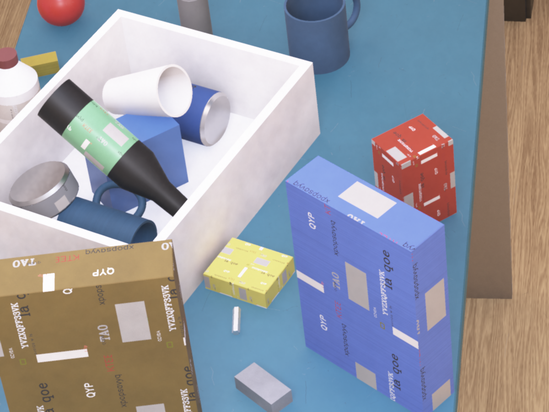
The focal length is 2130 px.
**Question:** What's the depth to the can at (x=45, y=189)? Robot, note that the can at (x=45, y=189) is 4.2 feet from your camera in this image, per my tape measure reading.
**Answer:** 4.2 feet

